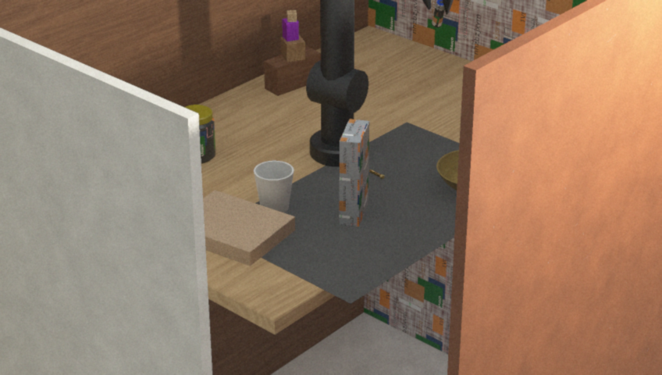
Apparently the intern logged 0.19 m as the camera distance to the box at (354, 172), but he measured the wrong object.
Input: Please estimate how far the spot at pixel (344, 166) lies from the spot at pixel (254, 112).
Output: 0.5 m.
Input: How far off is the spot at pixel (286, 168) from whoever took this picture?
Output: 2.54 m.
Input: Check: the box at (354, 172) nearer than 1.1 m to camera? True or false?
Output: False.
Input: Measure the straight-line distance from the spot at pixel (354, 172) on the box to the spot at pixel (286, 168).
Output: 0.16 m.
